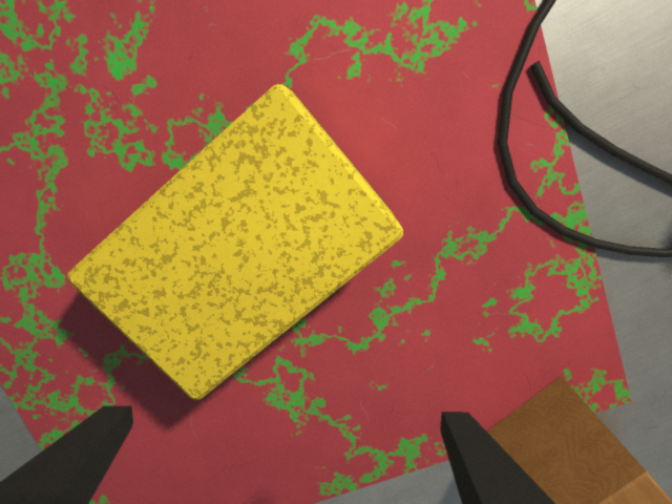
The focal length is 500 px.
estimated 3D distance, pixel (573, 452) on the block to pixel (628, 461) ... 24 millimetres
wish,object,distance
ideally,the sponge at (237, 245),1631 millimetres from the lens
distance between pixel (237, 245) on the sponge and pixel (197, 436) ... 123 millimetres
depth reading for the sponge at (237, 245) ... 189 millimetres
